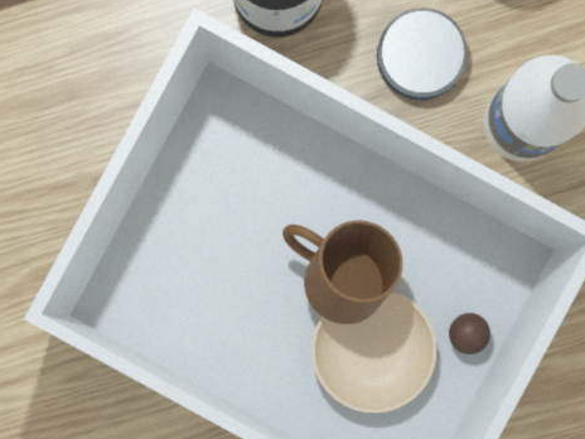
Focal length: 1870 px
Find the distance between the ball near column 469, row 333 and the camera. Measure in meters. The ball near column 469, row 333 sits about 1.76 metres away.
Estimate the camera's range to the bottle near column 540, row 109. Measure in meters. Its depth is about 1.58 metres.
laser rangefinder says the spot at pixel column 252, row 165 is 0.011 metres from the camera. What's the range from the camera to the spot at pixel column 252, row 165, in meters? 0.011 metres can't be right. It looks like about 1.8 metres.
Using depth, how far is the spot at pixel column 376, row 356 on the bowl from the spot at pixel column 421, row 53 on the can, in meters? My estimate is 0.29 metres.
